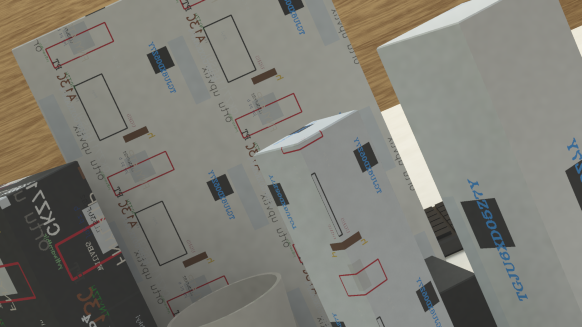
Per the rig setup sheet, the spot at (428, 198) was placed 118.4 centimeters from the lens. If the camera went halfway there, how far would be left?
59.2 centimeters.
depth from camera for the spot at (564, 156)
Approximately 61.7 centimeters.
